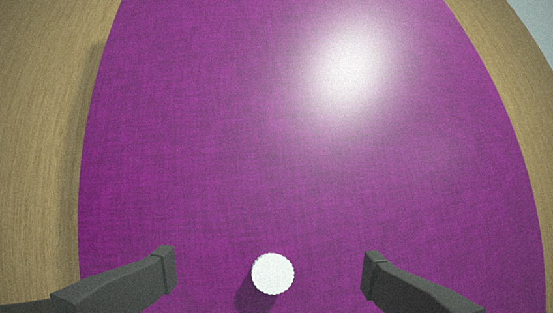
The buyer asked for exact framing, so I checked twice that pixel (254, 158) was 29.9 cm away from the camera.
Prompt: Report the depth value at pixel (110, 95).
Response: 30.7 cm

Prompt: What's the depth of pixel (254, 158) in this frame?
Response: 29.9 cm

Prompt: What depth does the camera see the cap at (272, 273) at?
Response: 23 cm

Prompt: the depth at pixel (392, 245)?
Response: 28 cm

